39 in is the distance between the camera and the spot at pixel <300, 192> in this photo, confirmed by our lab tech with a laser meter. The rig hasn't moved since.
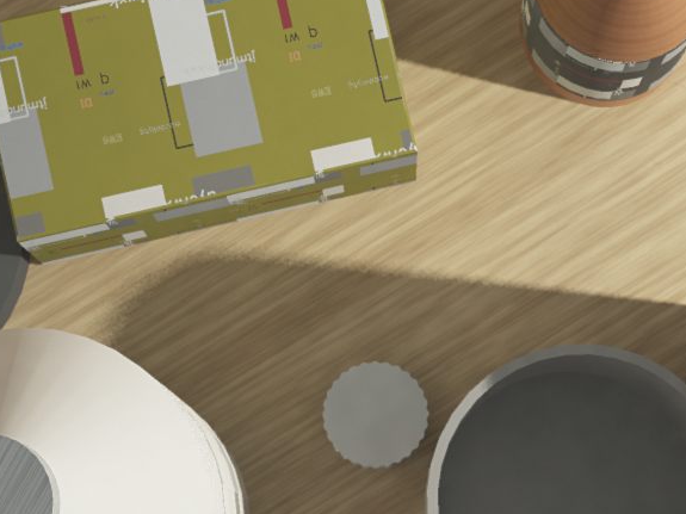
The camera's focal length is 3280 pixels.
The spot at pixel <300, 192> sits 39 in from the camera.
